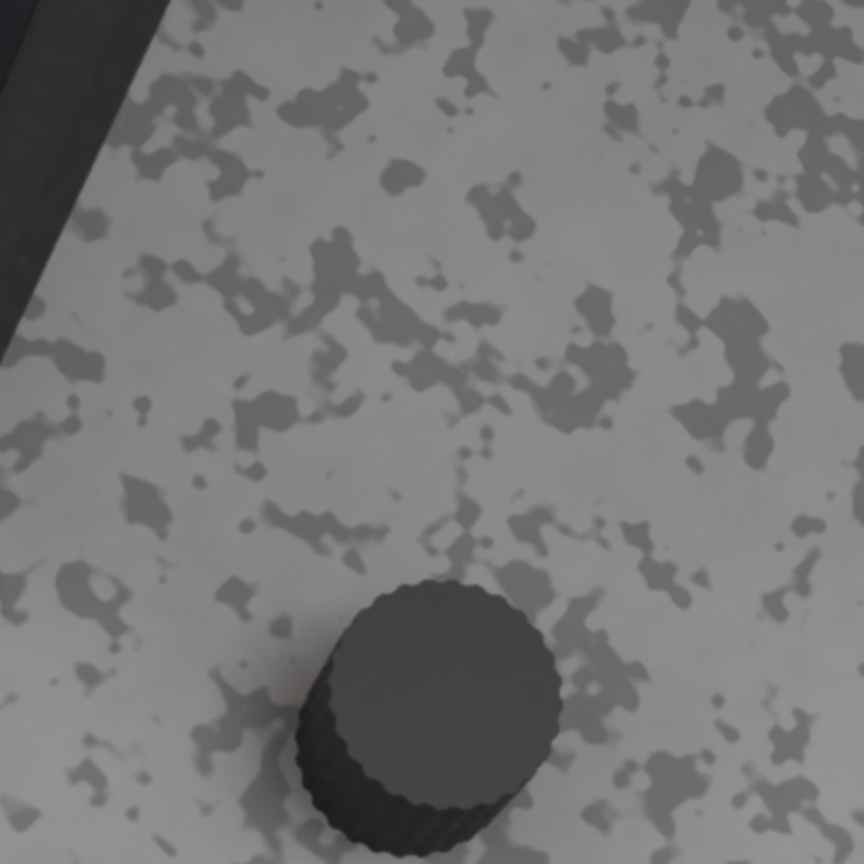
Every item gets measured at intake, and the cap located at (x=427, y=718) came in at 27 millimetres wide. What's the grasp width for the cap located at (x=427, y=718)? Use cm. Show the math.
Physical size ≈ 2.7 cm (as stated)
So the width is 2.7 cm.
